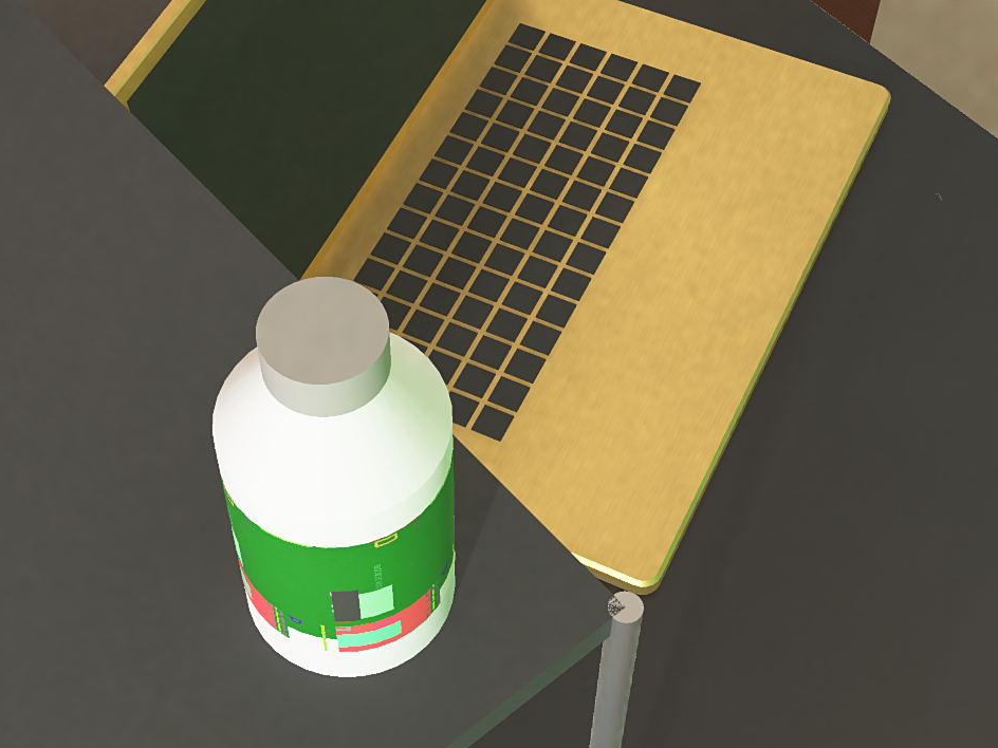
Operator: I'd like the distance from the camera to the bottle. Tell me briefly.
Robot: Around 42.5 centimeters.
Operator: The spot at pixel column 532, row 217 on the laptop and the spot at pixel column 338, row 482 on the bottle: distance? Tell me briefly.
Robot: Looks like 57.6 centimeters.
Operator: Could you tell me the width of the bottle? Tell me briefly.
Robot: 5.5 centimeters
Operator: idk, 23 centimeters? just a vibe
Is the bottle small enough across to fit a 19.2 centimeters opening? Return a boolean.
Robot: true
